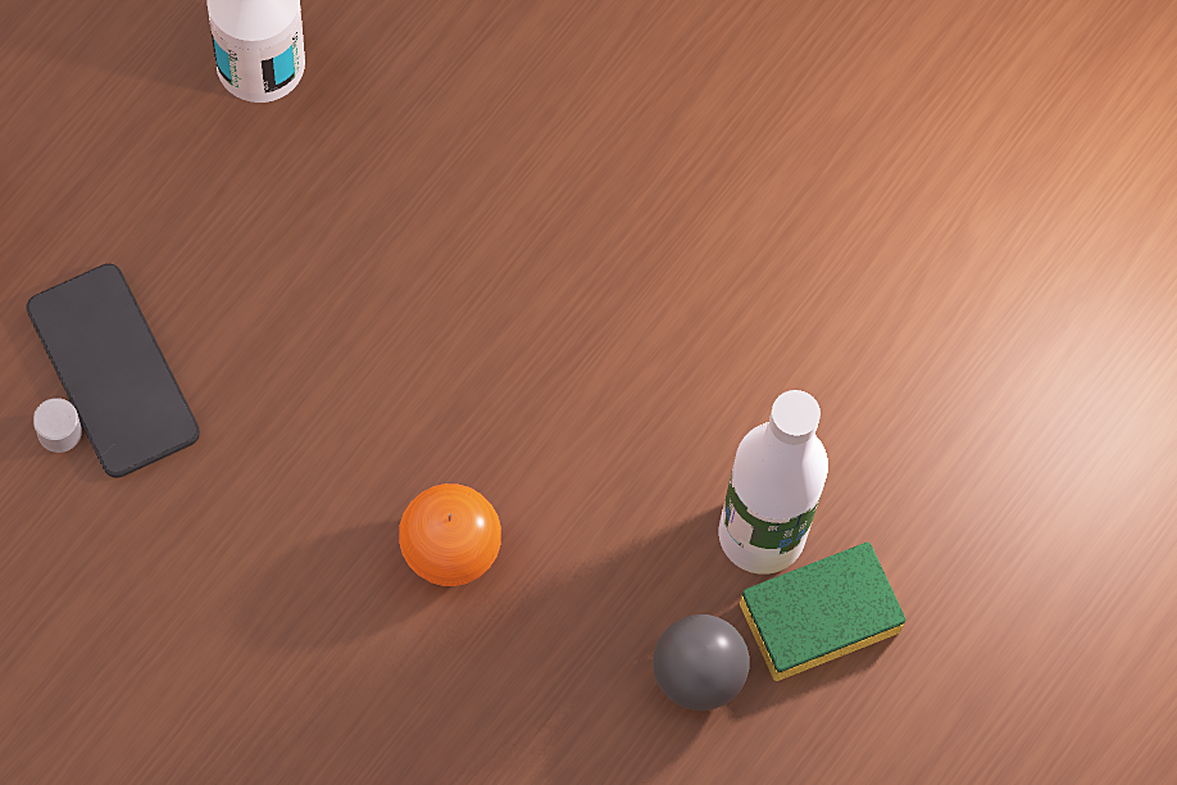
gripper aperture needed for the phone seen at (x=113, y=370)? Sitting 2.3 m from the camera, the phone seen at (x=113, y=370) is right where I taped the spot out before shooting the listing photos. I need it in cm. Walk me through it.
Depth: about 230.0 cm (given)
Edges: (67, 392), (158, 348)
Size in pixels = sqrt((158 - 67)^2 + (392 - 348)^2) = 101 px
Focal length: about 3300 px
Real size = depth * size in pixels / focal length = 230.0 * 101 / 3300 = 7.0 cm
